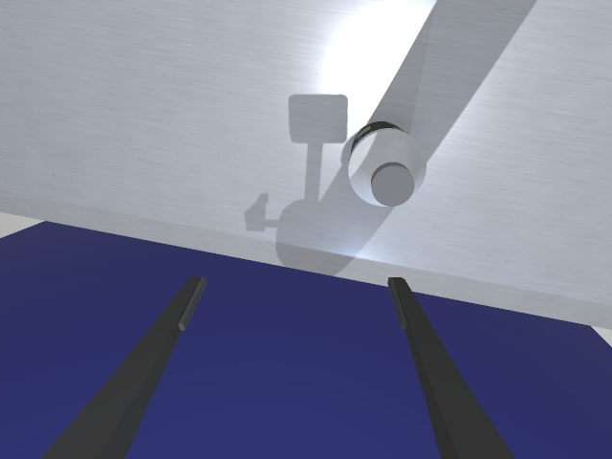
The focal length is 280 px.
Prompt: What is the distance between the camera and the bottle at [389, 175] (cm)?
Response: 19

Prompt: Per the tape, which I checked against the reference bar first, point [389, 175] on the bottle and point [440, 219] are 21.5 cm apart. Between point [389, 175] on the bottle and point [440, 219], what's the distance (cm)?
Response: 21.5

